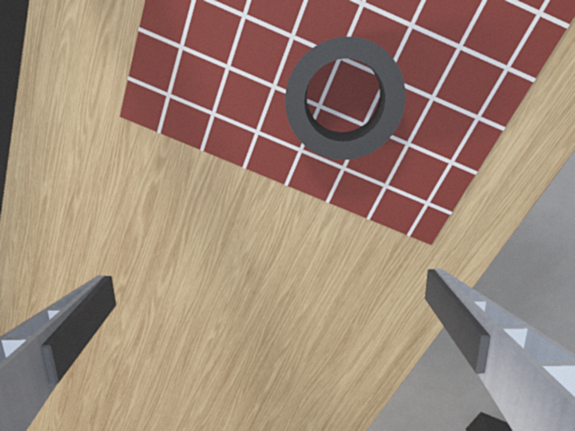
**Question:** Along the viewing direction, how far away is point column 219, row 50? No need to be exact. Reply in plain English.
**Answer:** About 42 cm.

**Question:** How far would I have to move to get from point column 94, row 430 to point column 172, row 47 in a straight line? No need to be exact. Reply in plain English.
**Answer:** ~62 cm

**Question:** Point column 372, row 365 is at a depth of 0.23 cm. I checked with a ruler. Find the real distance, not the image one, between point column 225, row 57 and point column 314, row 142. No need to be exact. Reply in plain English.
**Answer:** Straight line: 13 cm.

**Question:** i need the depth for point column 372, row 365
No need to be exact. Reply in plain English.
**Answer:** About 56 cm, going by the photo. Is 0.23 cm a typo?

